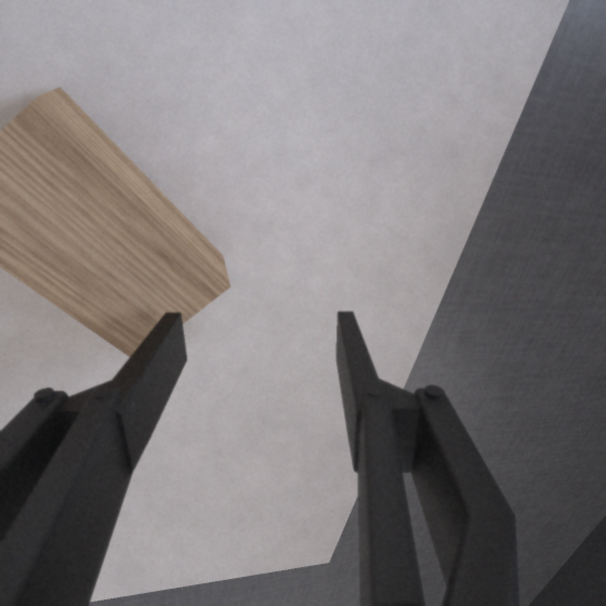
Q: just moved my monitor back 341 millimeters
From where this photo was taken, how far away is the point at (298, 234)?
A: 198 millimeters.
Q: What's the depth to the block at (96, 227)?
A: 144 millimeters.
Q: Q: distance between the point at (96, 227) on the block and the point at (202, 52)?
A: 74 millimeters.
